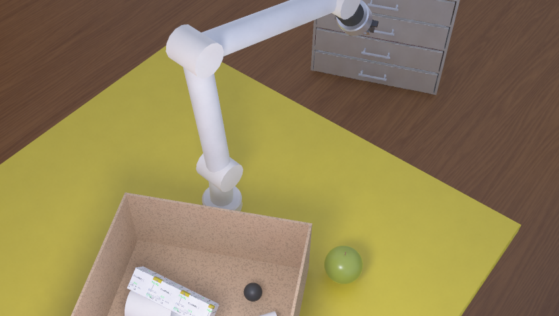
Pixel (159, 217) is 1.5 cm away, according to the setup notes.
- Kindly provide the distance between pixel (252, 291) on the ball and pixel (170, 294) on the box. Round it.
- 0.2 m
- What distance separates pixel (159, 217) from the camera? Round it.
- 1.5 cm can't be right. It looks like about 1.5 m.
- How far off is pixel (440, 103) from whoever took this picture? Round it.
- 3 m
